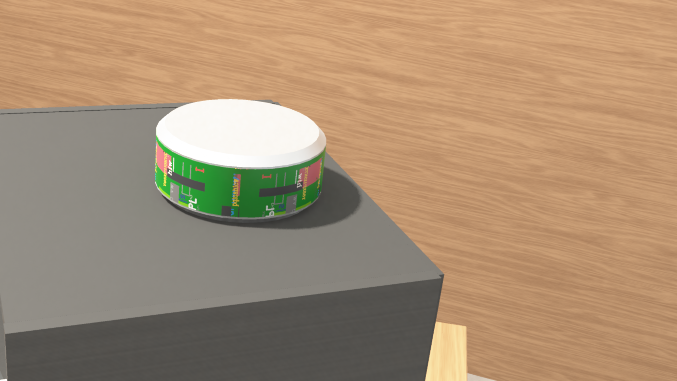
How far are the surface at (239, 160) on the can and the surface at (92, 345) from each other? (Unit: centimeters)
11.2
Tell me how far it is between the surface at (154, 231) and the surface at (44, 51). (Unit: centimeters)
238.2
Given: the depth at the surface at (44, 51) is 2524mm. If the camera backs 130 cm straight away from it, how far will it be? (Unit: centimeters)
382.4
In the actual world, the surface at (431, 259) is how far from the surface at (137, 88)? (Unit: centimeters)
92.7
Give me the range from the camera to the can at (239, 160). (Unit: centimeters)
40.1
